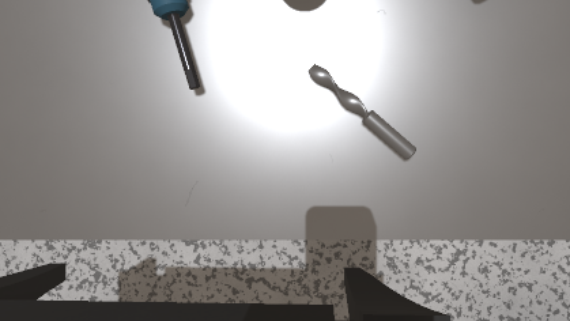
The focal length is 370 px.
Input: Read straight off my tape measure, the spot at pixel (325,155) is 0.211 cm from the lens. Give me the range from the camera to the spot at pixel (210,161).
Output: 0.217 m.
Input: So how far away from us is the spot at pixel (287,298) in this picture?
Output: 0.22 m, roughly.
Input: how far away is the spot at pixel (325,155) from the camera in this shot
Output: I think there's been a mix-up: it looks like 0.211 m, not 0.211 cm.
